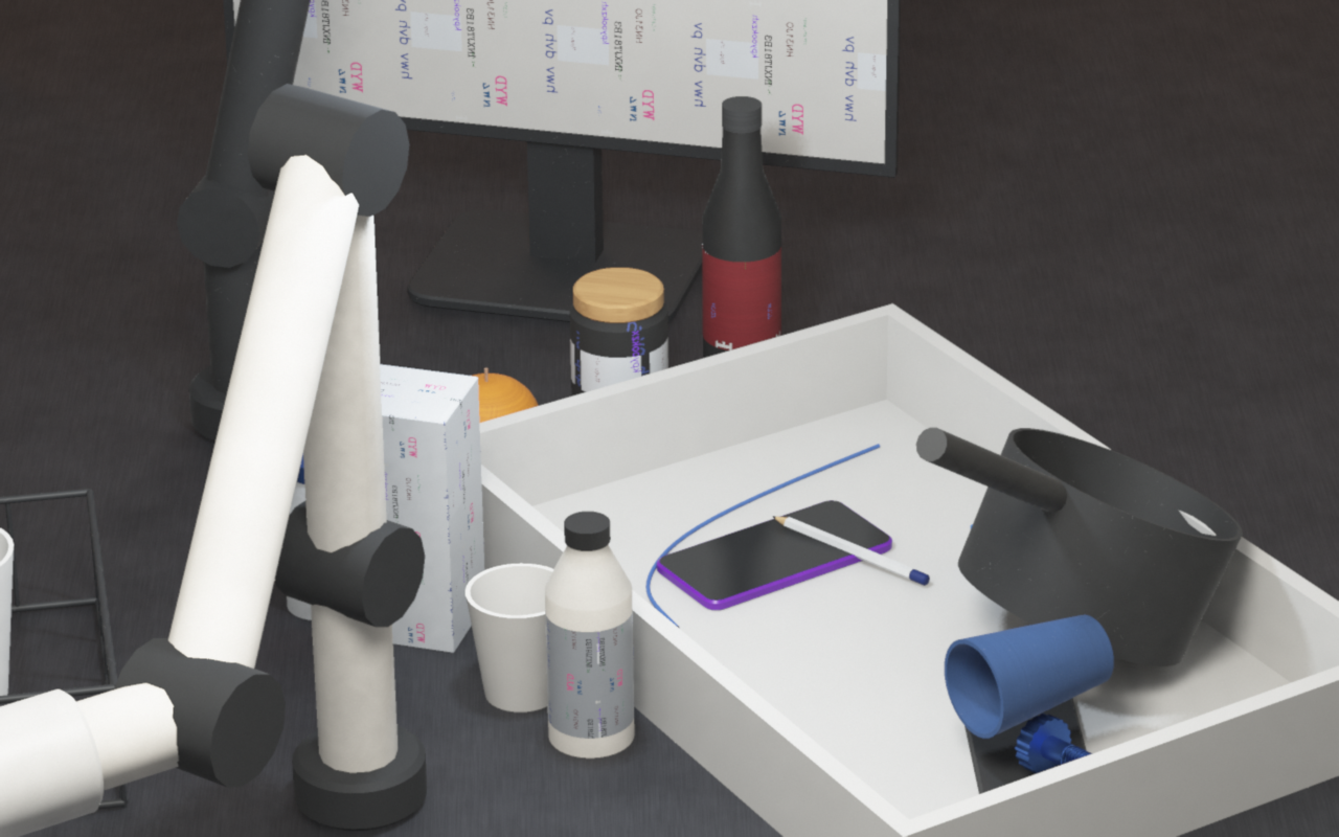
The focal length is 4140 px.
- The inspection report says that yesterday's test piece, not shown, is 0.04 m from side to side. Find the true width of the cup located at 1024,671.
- 0.06 m, roughly.
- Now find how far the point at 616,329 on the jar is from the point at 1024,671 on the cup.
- roughly 0.54 m
